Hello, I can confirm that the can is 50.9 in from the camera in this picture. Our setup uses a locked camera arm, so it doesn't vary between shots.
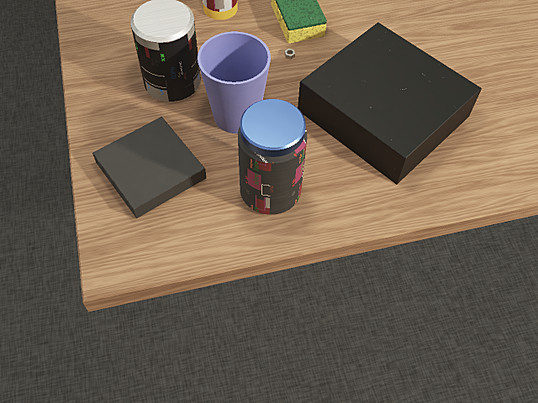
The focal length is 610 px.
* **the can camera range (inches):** 50.9
